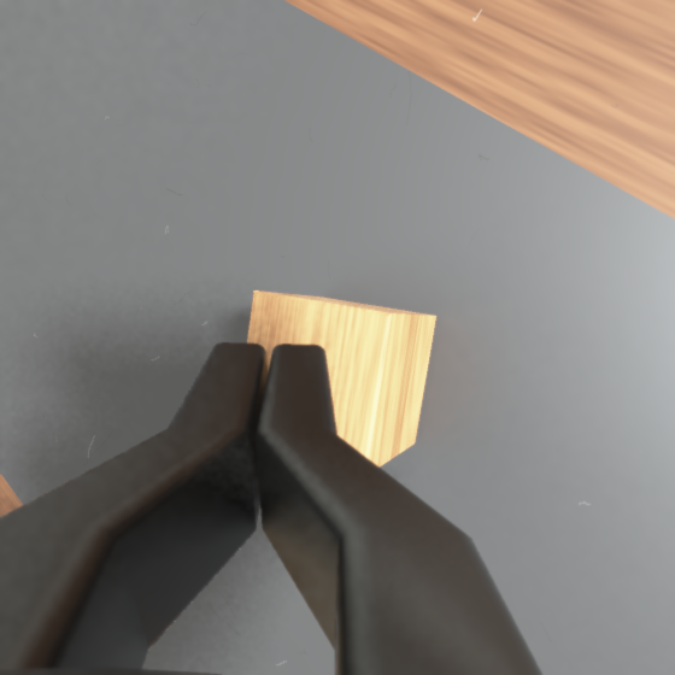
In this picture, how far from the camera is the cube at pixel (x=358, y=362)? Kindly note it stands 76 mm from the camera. 76 mm
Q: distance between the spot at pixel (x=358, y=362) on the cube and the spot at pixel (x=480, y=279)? 30 mm
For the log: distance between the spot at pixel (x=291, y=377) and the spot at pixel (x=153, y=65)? 106 mm
